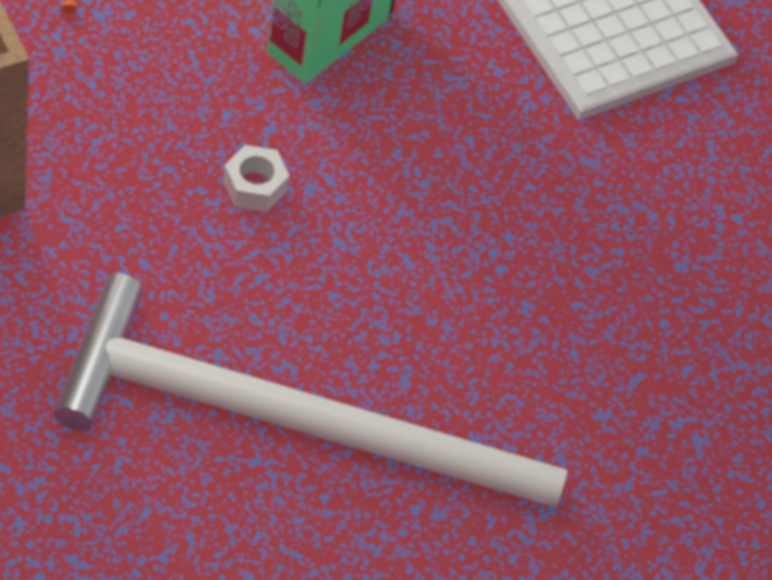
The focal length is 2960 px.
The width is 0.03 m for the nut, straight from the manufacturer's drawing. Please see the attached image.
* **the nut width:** 0.03 m
